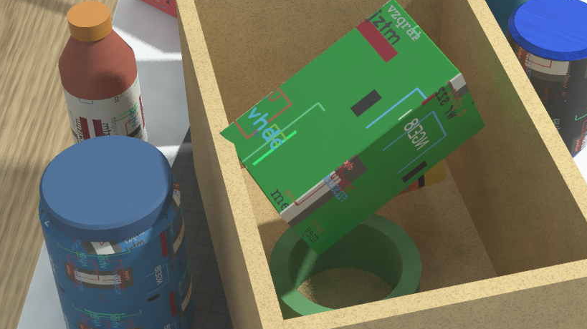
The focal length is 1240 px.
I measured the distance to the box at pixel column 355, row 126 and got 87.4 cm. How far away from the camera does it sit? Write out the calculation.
Distance = 87.4 cm (your figure)
No estimate is needed, so the answer is 87.4 cm.
